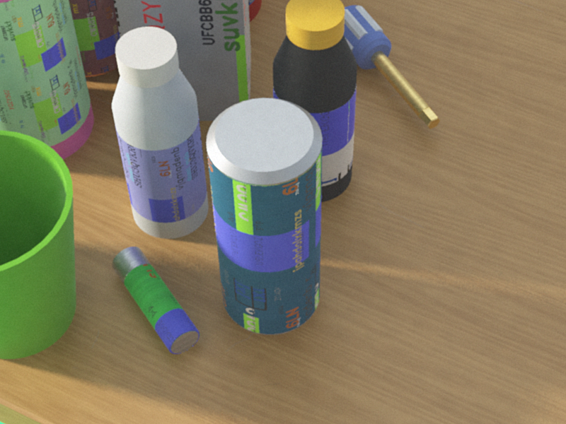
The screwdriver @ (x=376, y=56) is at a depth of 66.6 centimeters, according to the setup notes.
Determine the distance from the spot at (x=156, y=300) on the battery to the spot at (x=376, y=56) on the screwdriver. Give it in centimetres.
20.9
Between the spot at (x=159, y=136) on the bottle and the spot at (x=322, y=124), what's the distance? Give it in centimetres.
8.4
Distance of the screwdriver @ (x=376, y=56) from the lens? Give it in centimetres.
66.6
